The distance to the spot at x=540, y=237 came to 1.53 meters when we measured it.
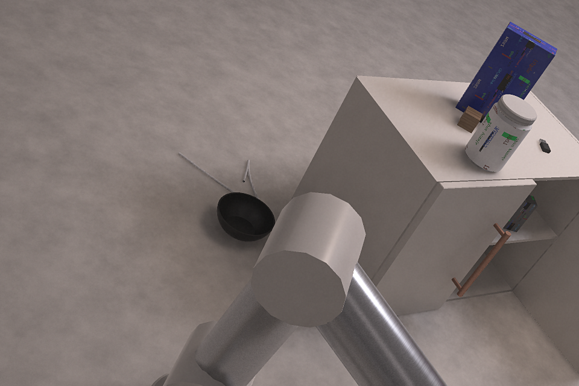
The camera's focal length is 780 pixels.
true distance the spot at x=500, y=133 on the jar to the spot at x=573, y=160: 0.28 meters
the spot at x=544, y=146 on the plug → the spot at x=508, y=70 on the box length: 0.17 meters
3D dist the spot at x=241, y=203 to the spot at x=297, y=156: 0.27 meters
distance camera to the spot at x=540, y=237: 1.53 meters
